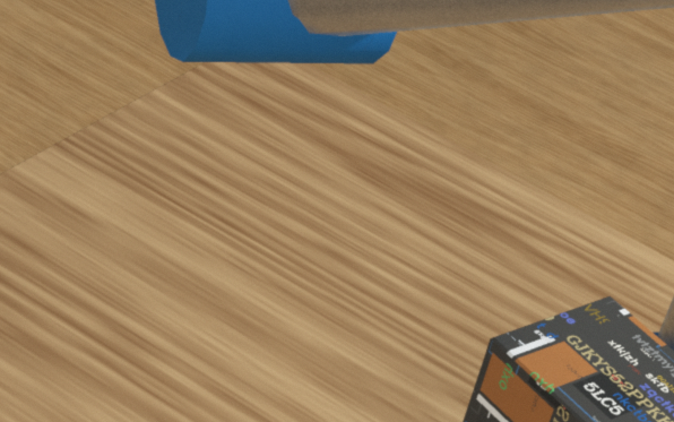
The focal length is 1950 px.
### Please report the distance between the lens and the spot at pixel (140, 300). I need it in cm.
about 105.6 centimetres

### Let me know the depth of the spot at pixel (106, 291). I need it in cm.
about 105.6 centimetres

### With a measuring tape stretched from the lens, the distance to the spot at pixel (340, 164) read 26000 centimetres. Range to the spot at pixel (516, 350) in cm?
about 61.1 centimetres

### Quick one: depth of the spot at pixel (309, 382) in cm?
about 103 centimetres

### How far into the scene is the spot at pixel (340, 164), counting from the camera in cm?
That 26000 centimetres doesn't fit this picture. I'd estimate 120.6 centimetres.

